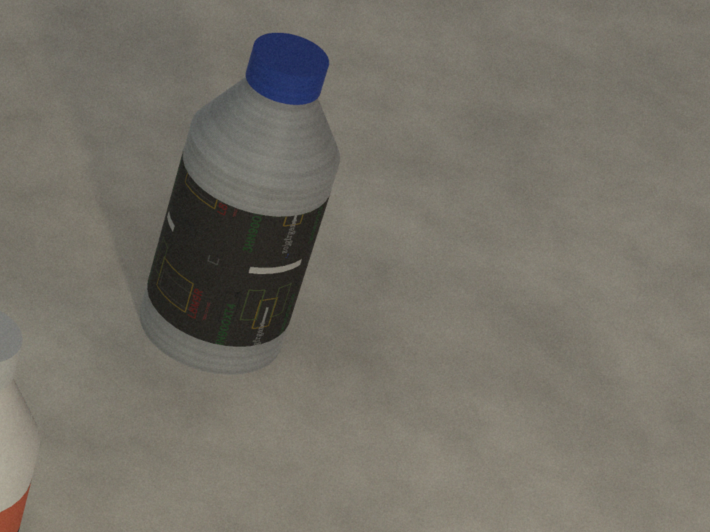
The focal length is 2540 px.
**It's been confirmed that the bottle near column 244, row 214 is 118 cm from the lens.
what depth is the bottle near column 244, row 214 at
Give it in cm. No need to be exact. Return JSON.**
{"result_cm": 118}

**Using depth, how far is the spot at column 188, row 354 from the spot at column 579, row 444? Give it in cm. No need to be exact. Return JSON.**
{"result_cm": 20}

